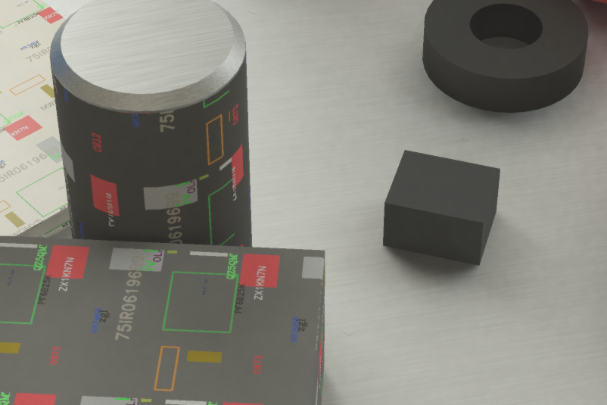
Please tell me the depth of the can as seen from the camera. 58.4 cm.
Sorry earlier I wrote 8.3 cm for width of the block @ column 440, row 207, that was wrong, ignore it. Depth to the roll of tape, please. 75.8 cm.
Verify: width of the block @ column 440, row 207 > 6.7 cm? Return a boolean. False
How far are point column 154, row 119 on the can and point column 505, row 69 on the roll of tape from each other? 21.6 cm.
